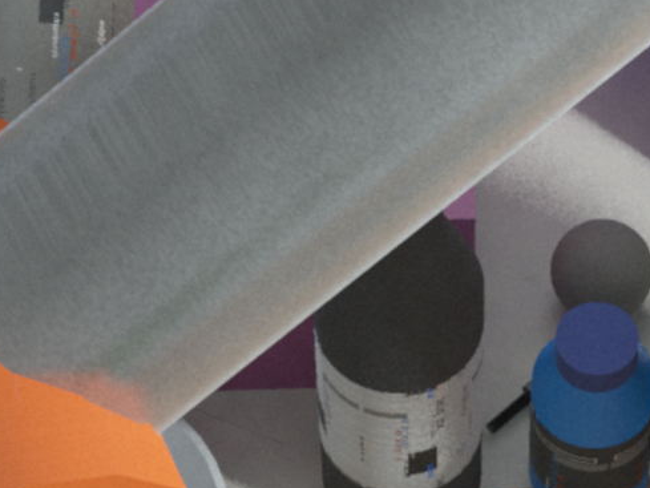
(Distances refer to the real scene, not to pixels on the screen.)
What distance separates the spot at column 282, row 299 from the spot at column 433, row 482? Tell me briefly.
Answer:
My estimate is 529 mm.
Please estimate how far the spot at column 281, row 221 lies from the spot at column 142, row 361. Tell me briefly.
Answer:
About 50 mm.
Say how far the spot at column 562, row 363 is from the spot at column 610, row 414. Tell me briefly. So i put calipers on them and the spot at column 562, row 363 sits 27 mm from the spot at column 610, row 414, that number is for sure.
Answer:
Straight line: 27 mm.
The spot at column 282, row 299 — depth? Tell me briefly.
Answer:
Depth: 988 mm.
